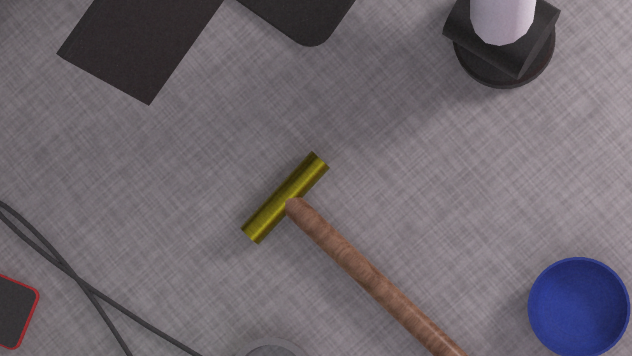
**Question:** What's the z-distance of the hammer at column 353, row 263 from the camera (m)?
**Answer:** 1.84 metres

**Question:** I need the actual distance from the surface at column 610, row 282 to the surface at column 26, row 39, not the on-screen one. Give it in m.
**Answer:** 0.68 metres

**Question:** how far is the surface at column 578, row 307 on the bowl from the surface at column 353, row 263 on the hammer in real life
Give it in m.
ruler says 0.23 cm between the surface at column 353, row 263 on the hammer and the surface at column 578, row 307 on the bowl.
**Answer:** 0.23 cm can't be right. It looks like about 0.23 metres.

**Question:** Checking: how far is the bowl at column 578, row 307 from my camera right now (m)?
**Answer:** 1.83 metres

